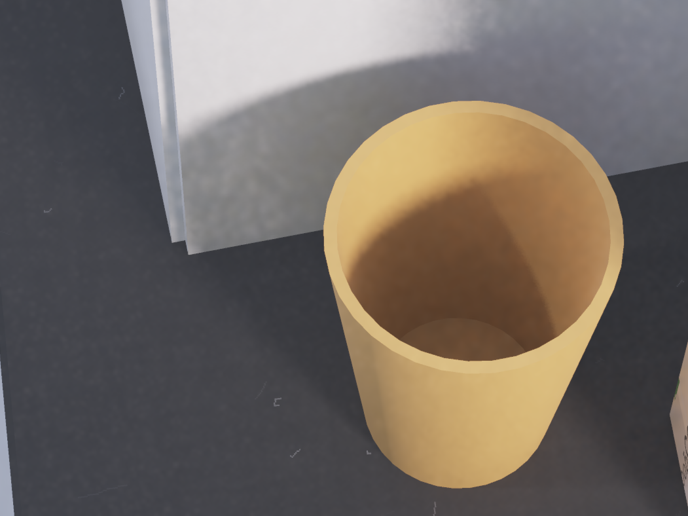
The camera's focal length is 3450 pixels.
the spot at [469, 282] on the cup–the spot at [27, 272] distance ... 11.5 centimetres
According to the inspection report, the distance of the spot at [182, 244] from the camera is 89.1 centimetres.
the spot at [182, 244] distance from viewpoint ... 89.1 centimetres
